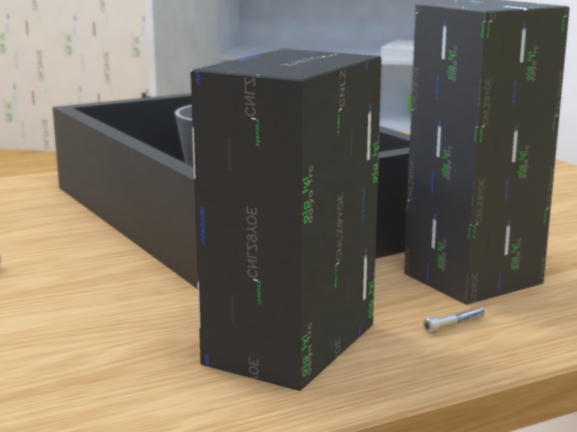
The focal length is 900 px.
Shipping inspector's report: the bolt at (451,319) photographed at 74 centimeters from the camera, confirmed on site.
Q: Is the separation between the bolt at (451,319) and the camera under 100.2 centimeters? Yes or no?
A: Yes.
